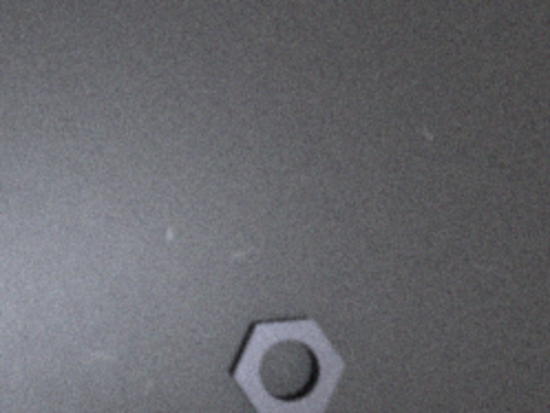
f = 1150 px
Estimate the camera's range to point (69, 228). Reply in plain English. The distance from the camera to point (69, 228) is 9 in.
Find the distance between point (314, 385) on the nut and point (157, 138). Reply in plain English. A string stretched from point (314, 385) on the nut to point (157, 138) would measure 2.3 in.
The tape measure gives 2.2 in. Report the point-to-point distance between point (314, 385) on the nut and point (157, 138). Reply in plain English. The 3D distance between point (314, 385) on the nut and point (157, 138) comes to 2.2 in.
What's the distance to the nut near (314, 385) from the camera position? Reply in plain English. Seen from the camera, the nut near (314, 385) lies at a depth of 8.5 in.
